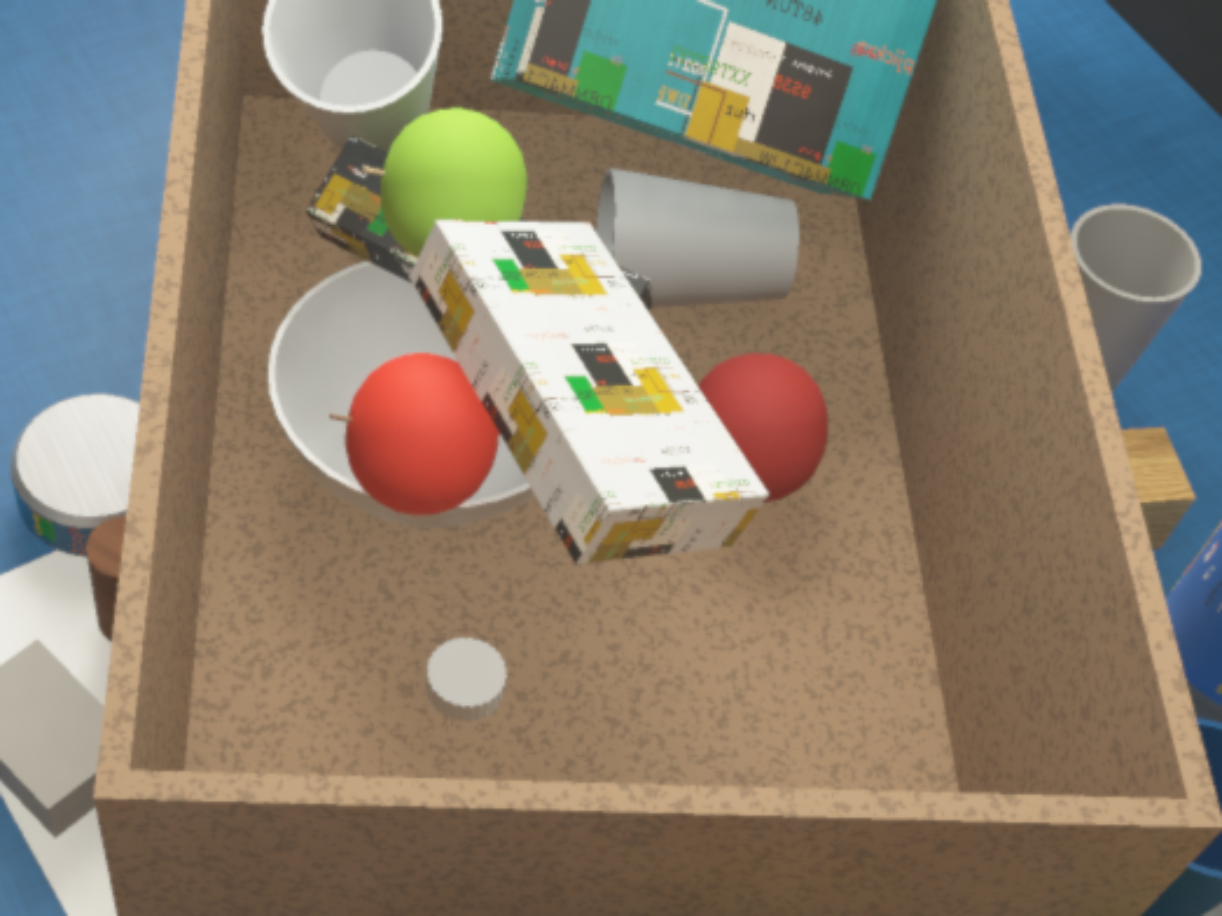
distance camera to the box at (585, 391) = 81 cm
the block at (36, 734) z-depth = 85 cm
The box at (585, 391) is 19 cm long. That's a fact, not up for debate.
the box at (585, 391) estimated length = 19 cm
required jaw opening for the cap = 4 cm
